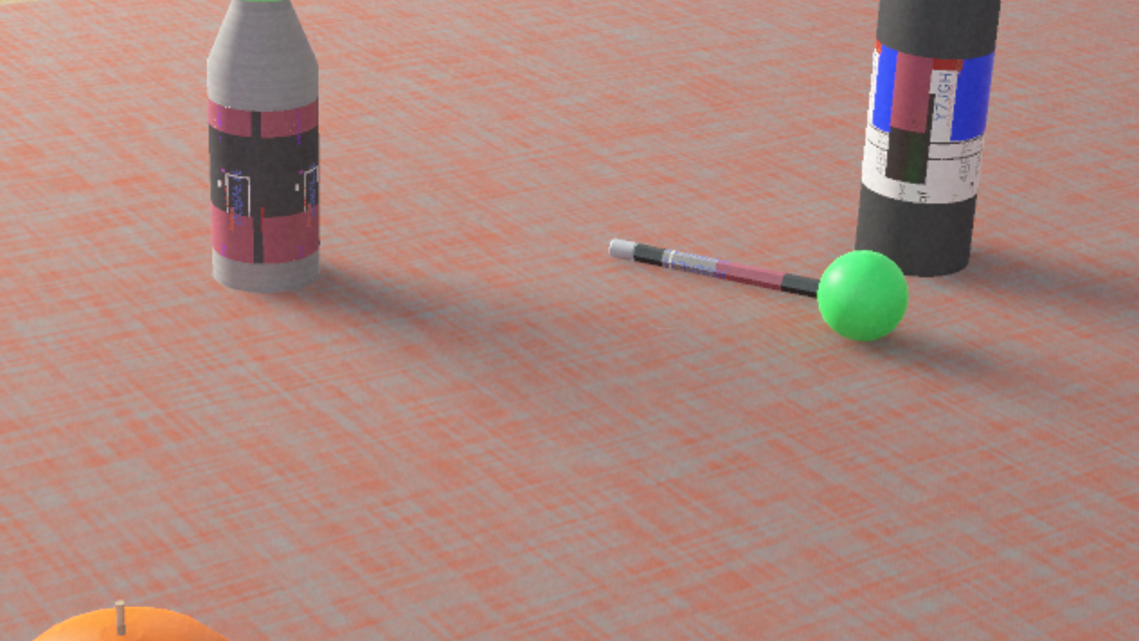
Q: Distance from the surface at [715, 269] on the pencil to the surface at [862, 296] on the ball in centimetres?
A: 10.7 centimeters
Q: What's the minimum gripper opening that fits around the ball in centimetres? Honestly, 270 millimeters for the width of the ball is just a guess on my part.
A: 4.1 centimeters
